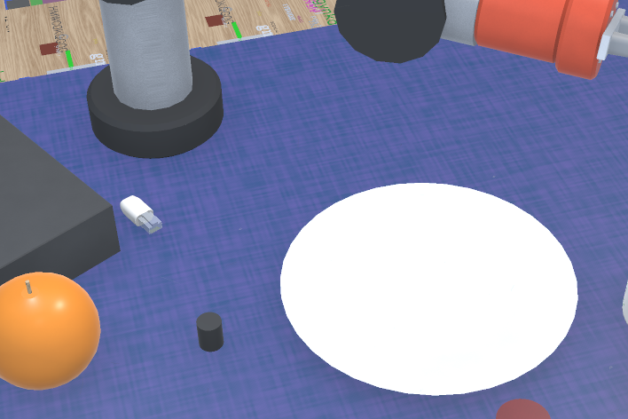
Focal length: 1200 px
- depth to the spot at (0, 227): 855 mm
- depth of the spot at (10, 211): 867 mm
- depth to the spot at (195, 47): 2744 mm
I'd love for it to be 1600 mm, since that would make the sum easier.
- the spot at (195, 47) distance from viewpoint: 2744 mm
